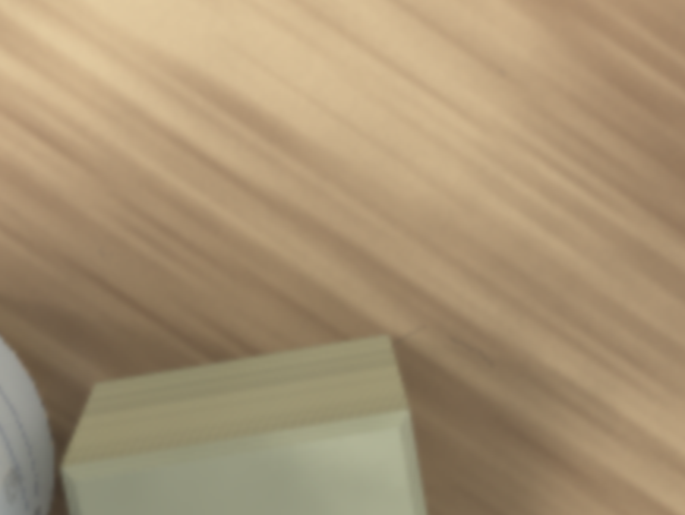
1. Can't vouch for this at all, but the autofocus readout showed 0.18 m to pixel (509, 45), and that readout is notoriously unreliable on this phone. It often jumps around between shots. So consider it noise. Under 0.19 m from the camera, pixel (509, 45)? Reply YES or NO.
NO
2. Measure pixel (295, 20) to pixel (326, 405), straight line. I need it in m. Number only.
0.05
